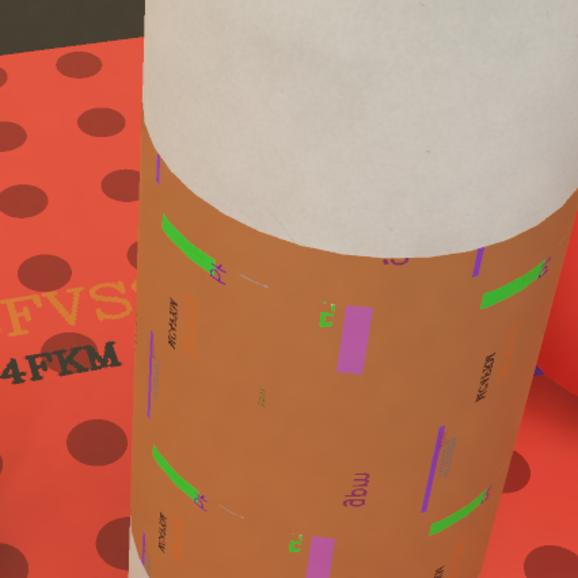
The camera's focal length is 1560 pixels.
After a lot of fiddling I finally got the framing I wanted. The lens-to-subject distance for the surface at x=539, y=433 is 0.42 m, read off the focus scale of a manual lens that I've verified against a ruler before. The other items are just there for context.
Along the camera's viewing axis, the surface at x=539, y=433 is 0.42 m out.
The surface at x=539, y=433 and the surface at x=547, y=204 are 0.18 m apart.
